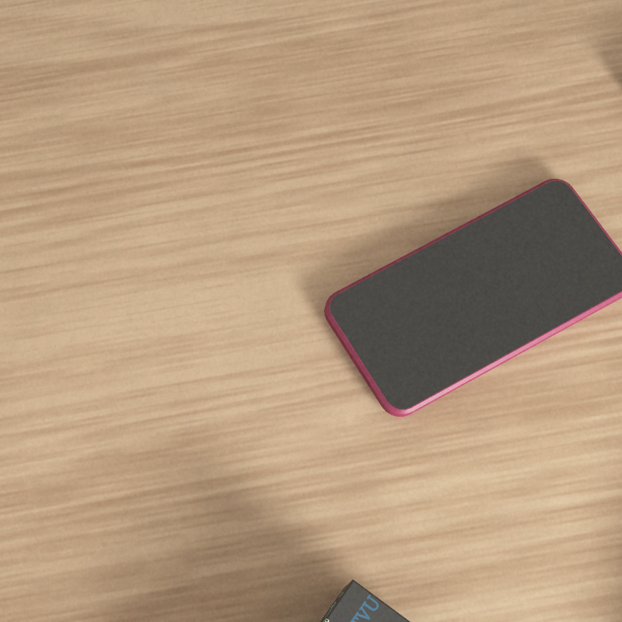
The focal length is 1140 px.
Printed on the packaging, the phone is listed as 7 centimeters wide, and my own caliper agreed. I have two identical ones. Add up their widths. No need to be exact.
14 centimeters

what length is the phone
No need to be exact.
approximately 14 centimeters

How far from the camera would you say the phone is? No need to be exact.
approximately 56 centimeters

